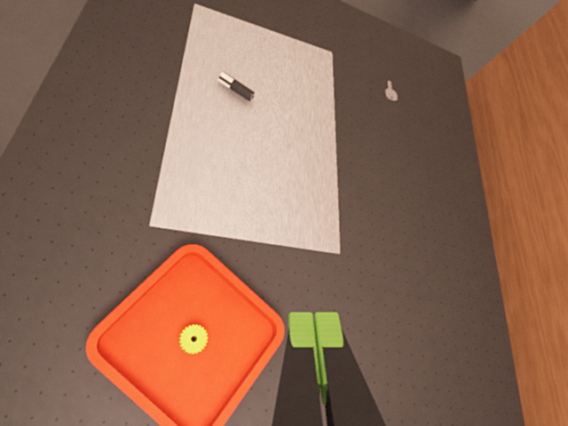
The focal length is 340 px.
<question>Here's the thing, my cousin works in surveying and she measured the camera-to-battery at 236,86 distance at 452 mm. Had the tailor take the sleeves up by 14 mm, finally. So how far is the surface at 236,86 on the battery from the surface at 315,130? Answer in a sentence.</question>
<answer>A straight line from the surface at 236,86 on the battery to the surface at 315,130 would be 125 mm long.</answer>
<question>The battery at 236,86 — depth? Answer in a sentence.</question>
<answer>The z-distance from the camera to the battery at 236,86 is 452 mm.</answer>
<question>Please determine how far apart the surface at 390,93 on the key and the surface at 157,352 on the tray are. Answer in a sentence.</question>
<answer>In the real scene, the surface at 390,93 on the key and the surface at 157,352 on the tray are separated by 520 mm, point to point.</answer>
